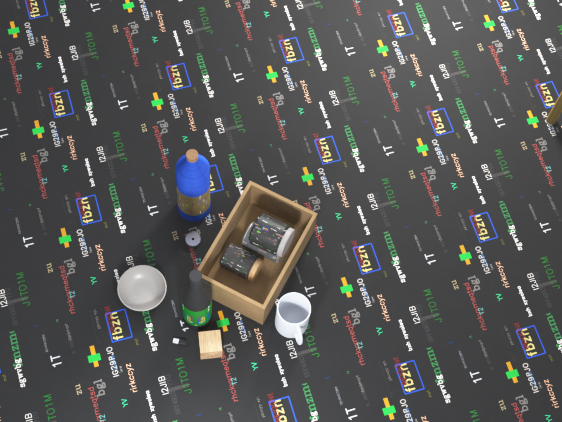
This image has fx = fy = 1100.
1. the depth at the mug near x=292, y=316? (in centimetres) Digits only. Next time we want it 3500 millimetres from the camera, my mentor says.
287
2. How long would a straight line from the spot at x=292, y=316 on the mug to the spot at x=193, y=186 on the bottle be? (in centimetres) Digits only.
43
